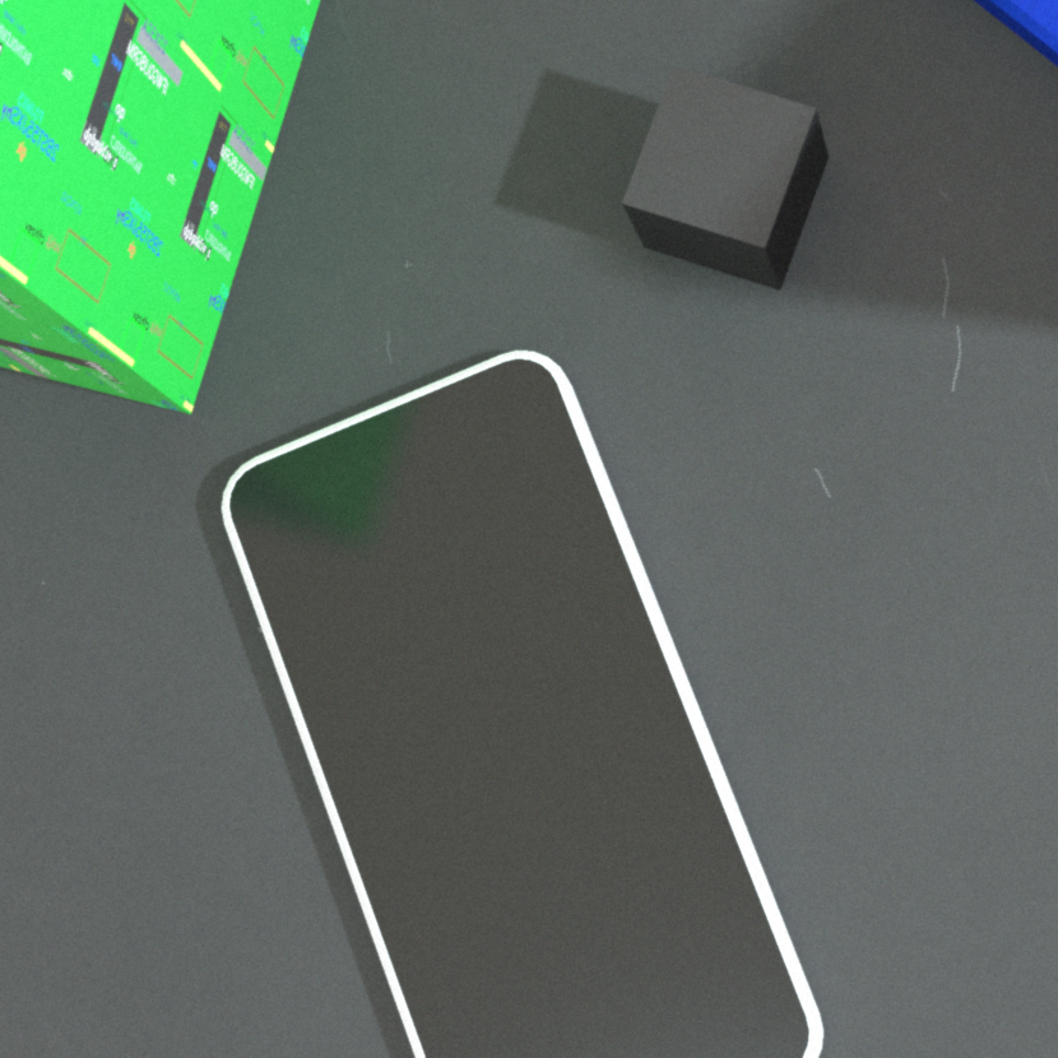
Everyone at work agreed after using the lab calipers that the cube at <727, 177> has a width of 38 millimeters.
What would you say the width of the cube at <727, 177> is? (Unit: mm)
38 millimeters
